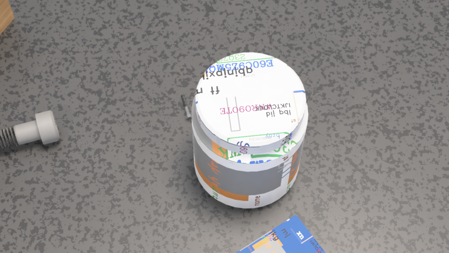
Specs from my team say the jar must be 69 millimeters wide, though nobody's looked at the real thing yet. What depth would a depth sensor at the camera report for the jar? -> Around 521 millimeters
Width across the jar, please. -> Around 77 millimeters
